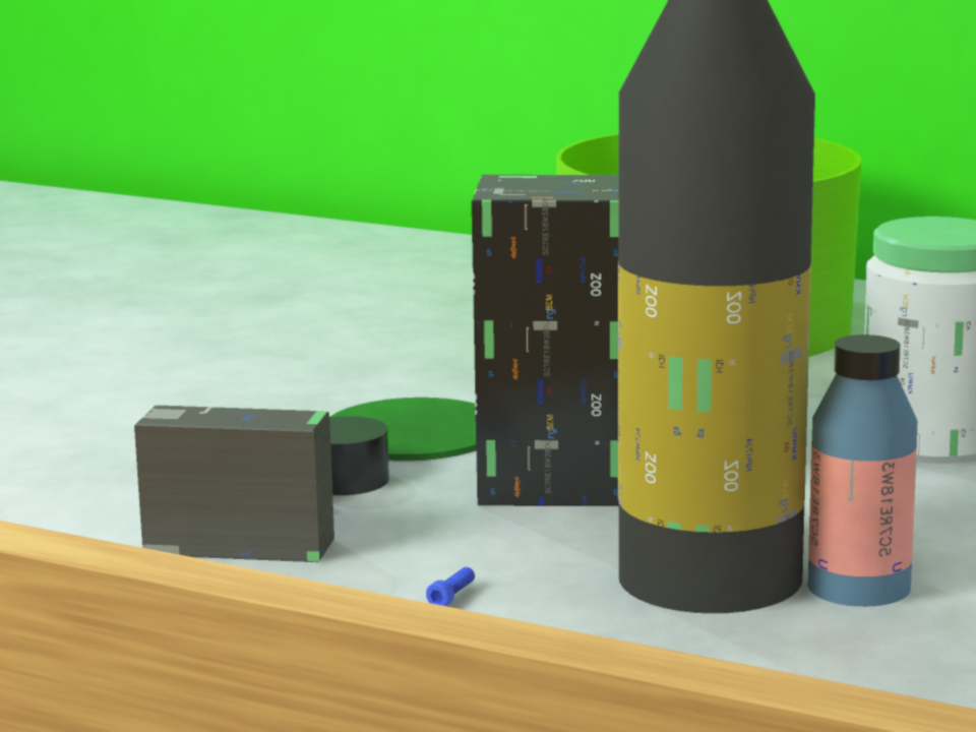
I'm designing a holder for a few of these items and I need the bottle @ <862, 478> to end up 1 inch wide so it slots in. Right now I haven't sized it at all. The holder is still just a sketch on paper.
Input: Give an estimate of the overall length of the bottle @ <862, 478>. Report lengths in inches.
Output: 5
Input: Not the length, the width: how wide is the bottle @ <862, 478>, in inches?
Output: 2
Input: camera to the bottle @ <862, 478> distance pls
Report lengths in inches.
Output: 39
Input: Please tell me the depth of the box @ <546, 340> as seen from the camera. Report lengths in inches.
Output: 44
